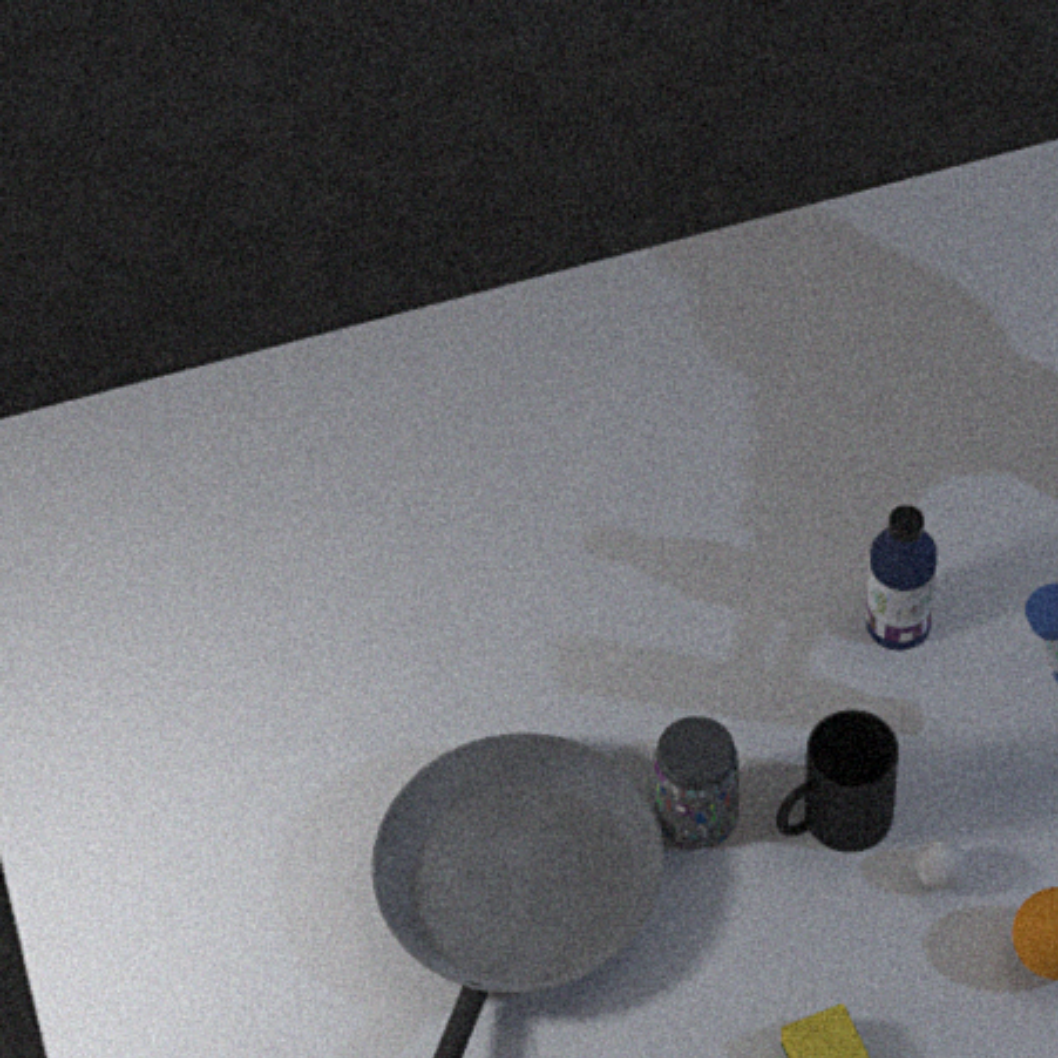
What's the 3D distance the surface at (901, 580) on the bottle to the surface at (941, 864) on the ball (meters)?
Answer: About 0.24 m.
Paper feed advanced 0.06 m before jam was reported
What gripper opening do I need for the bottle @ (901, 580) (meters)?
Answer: About 0.06 m.
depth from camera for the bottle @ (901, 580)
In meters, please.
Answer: About 2.54 m.
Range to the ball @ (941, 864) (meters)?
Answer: About 2.48 m.
